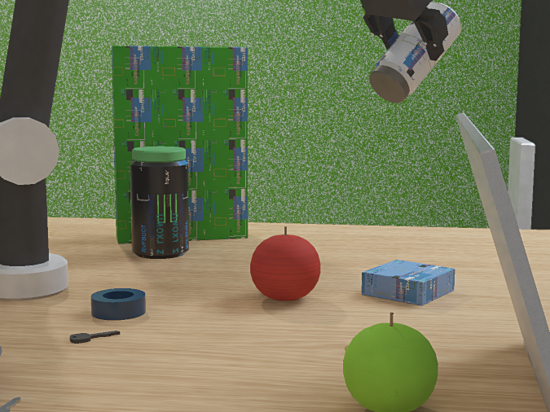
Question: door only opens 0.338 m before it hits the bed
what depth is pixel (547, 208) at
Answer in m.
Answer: 4.406 m

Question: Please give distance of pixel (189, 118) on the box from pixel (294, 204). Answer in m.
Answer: 3.027 m

